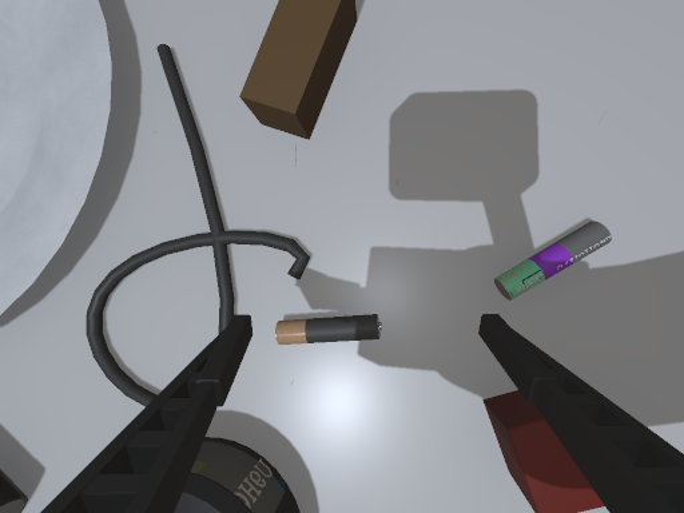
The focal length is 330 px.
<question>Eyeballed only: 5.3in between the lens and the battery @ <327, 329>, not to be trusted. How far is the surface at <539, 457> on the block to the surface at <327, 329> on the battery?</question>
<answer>3.3in</answer>
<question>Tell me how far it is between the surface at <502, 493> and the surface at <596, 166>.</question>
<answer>5.5in</answer>
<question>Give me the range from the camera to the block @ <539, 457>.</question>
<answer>4.1in</answer>
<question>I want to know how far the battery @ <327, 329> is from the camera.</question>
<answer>5.4in</answer>
